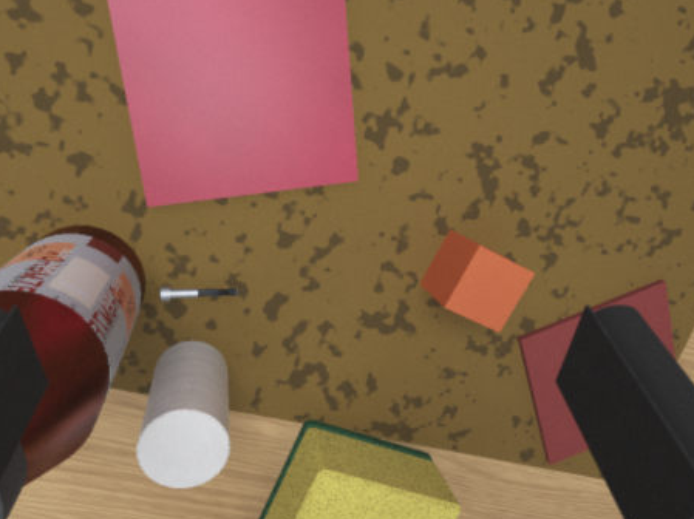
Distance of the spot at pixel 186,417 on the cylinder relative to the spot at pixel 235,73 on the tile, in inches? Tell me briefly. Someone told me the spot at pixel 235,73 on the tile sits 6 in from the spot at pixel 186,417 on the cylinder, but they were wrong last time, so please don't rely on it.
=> ~5.1 in
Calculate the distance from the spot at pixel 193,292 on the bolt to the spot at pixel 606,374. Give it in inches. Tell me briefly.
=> It comes to 6.6 in.
